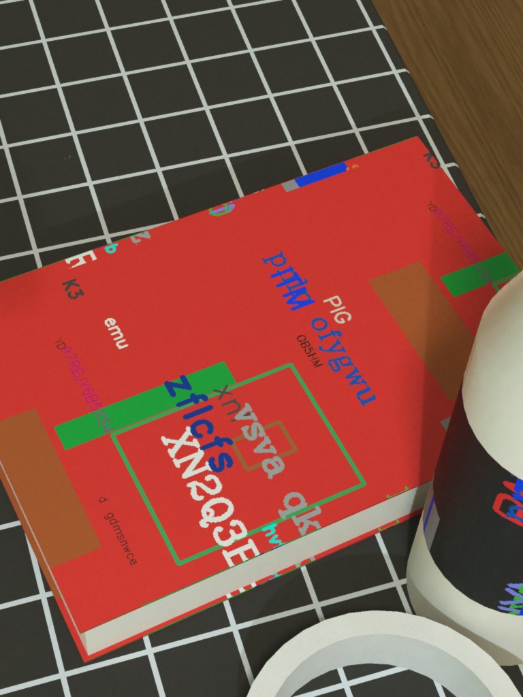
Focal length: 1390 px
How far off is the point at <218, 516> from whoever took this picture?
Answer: 45.9cm.
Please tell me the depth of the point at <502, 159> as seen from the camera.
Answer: 148.3cm.
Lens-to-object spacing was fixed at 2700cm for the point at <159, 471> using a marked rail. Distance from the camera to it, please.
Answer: About 46.8cm, going by the photo. Is 2700cm a typo?
